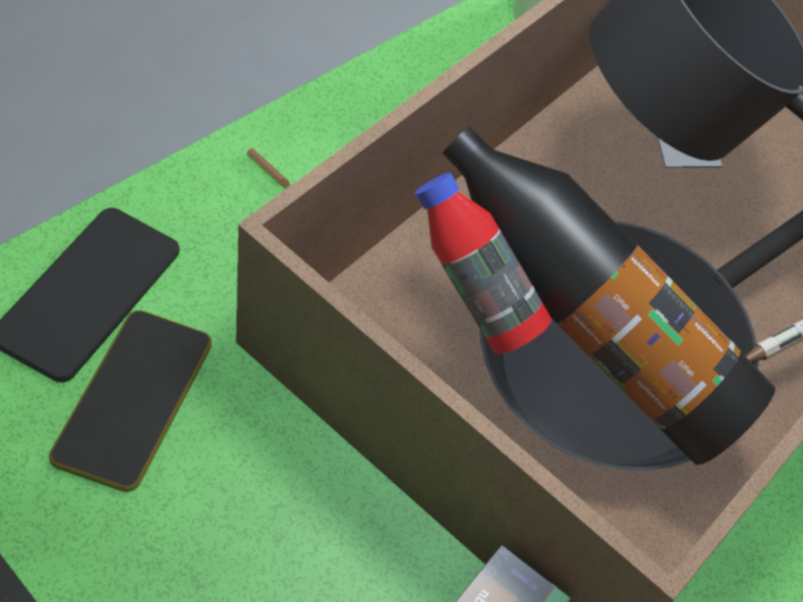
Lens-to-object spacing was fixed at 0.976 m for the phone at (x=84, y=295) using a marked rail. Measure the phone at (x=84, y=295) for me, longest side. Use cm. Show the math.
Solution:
Distance ≈ 97.6 cm (given)
Edges: (23, 363), (144, 223)
Size in pixels = √((144 - 23)² + (363 - 223)²) = 185 px
Focal length ≈ 1340 px
Actual size = distance · size in pixels / focal length = 97.6 · 185 / 1340 = 13.5 cm
